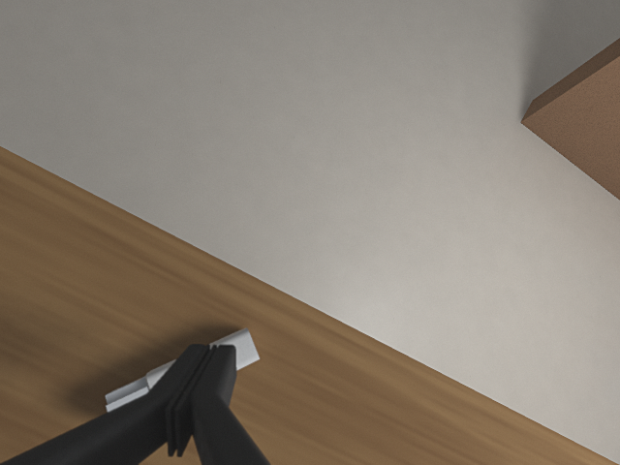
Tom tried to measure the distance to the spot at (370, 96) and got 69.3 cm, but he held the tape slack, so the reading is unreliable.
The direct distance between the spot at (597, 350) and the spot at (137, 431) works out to 135.8 cm.
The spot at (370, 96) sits 106.4 cm from the camera.
